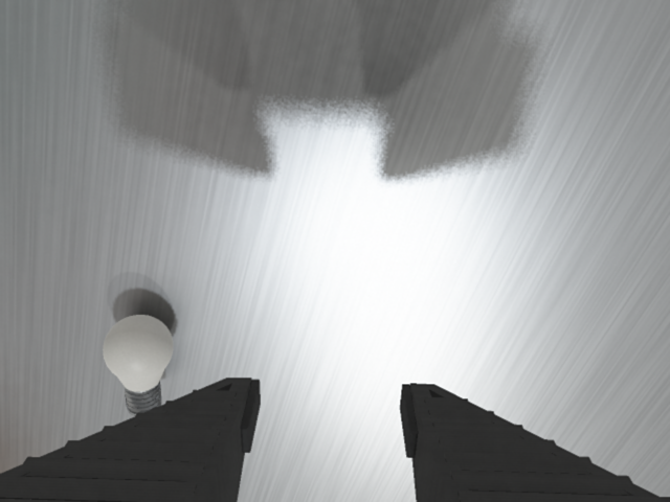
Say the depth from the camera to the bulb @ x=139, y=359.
Its depth is about 6.4 in.

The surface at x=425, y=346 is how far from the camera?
7.2 in from the camera.

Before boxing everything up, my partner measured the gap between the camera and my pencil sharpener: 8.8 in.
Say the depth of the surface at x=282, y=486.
Approximately 8.6 in.

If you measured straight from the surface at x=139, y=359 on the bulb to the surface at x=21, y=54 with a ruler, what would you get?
Around 3.6 in.

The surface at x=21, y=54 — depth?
Close to 5.6 in.

